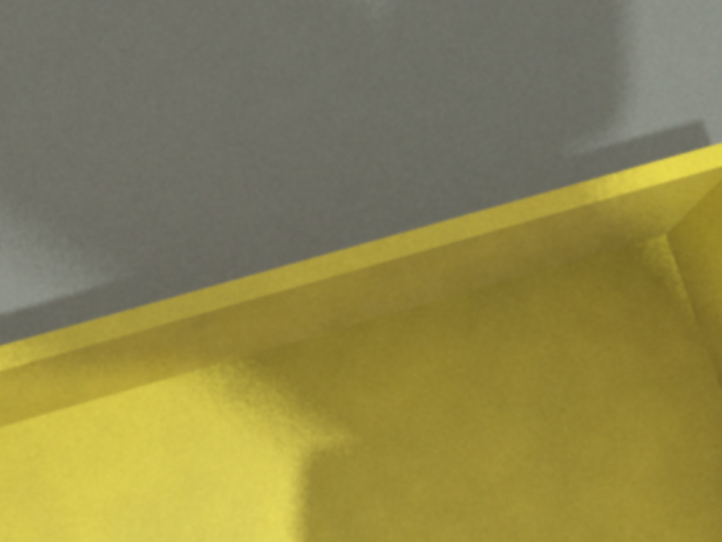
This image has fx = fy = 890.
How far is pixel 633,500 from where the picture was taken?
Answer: About 22.3 centimeters
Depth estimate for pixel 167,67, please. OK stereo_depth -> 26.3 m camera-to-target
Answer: 26.3 m can't be right. It looks like about 26.3 centimeters.
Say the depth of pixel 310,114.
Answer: About 25.7 centimeters
